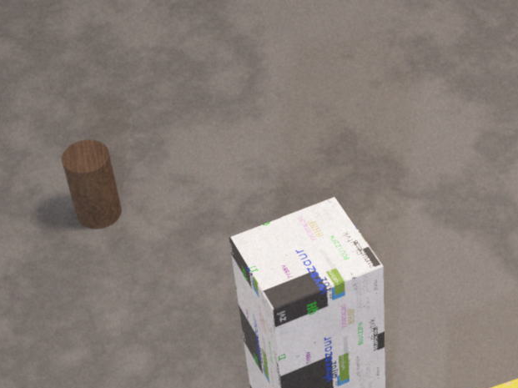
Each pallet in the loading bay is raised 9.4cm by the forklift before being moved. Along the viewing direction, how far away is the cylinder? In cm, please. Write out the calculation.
Actual span ≈ 7.6 cm
Endpoints: (81, 141), (103, 228)
Apparent span = √((103 - 81)² + (228 - 141)²) = 90 px
Focal length ≈ 1380 px
Distance from the camera = focal length · actual span / apparent span = 1380 · 7.6 / 90 = 116.5 cm
